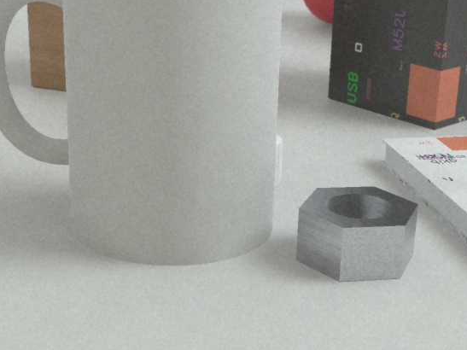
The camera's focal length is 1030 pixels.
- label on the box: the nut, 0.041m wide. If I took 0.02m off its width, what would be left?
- 0.021m
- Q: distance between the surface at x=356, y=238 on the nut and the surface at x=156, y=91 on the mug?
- approx. 0.082m
